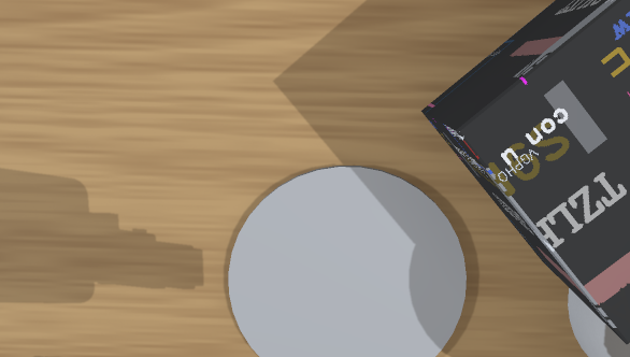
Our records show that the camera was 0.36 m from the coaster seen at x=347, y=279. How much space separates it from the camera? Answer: 0.36 m.
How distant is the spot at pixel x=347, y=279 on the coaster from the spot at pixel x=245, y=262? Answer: 0.058 m.
